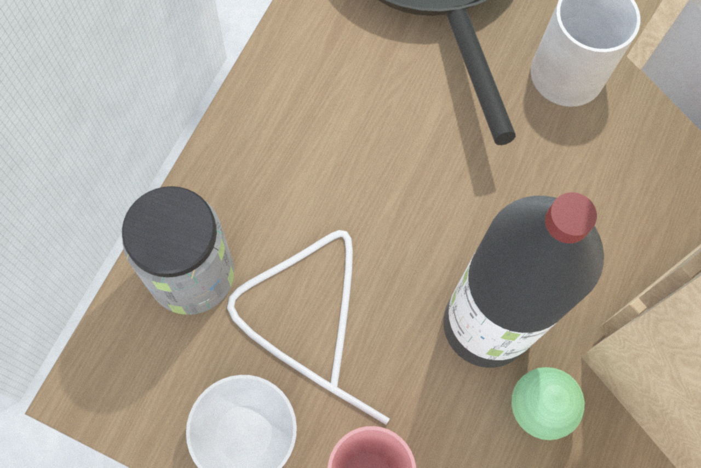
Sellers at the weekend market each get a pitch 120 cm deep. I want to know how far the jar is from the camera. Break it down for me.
True span ≈ 8.3 cm
Edge pixels: (139, 276), (220, 223)
Apparent span = √((220 − 139)² + (276 − 223)²) = 97 px
Focal length ≈ 860 px
Depth = focal length × true span ÷ apparent span = 860 × 8.3 ÷ 97 = 73.6 cm
